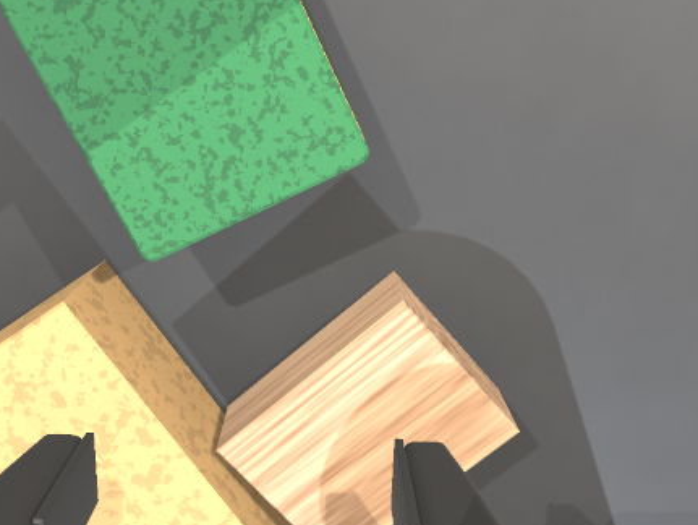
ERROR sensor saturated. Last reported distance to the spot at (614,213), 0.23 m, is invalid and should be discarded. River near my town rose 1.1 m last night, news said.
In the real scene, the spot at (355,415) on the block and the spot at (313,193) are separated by 0.06 m, point to point.
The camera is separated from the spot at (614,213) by 0.21 m.
